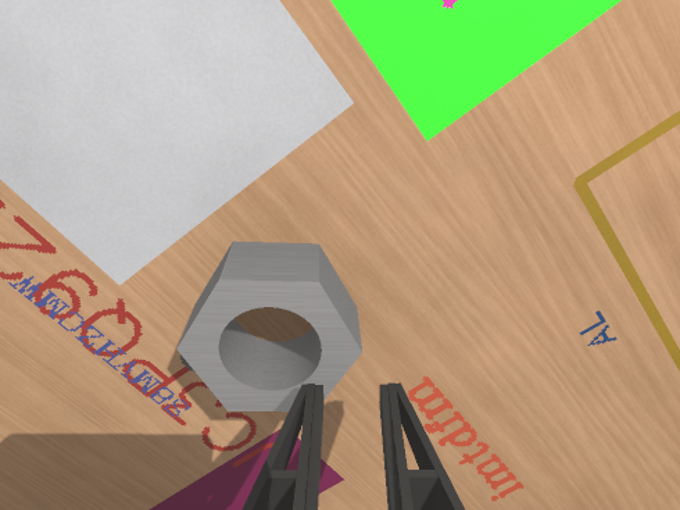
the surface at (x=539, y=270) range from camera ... 139mm
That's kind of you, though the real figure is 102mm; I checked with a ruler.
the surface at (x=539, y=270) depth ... 102mm
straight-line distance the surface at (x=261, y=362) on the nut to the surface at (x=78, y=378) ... 42mm
